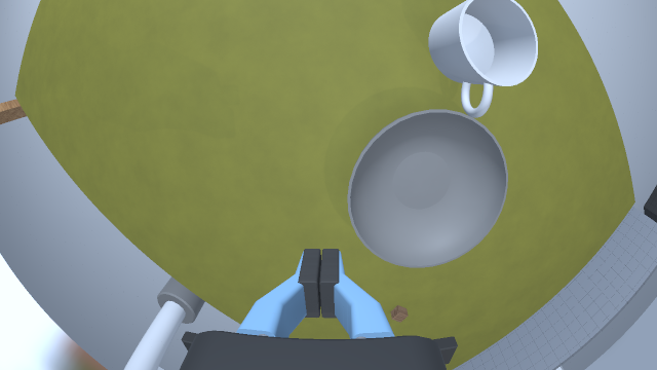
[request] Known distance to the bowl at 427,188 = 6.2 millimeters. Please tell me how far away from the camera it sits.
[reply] Roughly 327 millimeters. The 6.2 millimeters figure must have the wrong number or unit.
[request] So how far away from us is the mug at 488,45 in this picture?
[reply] Approx. 255 millimeters.
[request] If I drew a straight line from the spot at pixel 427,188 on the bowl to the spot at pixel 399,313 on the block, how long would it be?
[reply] Approx. 216 millimeters.
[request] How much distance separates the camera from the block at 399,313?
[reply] Approx. 392 millimeters.
